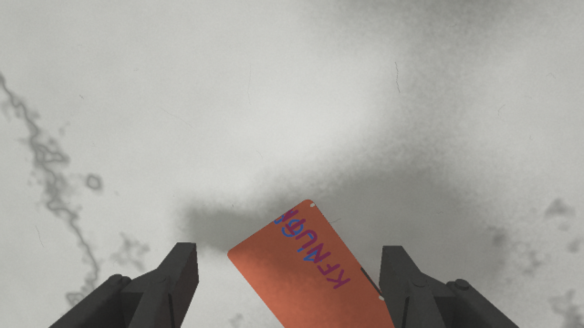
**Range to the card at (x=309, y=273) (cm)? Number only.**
17.9

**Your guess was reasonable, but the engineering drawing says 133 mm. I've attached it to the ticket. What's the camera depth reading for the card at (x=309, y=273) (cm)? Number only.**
13.3

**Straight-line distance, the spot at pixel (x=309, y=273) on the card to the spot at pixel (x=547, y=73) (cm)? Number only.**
10.1

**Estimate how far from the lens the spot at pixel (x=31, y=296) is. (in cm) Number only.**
15.4

